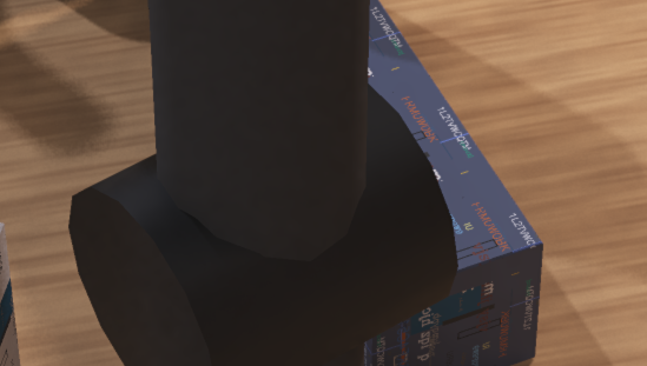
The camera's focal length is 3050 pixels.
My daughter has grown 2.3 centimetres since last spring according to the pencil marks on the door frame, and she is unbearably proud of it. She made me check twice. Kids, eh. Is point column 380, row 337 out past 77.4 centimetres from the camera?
Yes
